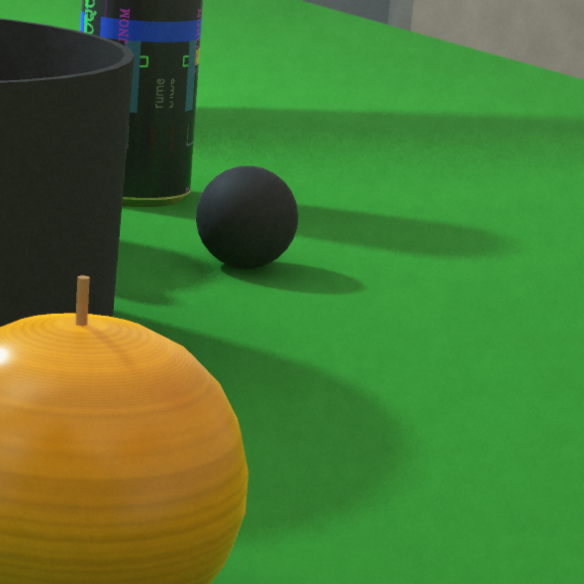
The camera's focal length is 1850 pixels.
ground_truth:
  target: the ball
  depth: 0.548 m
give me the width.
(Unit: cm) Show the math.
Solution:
Distance ≈ 54.8 cm (your figure)
Edges: (210, 253), (282, 181)
Apparent span = sqrt((282 - 210)^2 + (253 - 181)^2) = 102 px
True span = distance * apparent span / focal length = 54.8 * 102 / 1850 = 3.0 cm
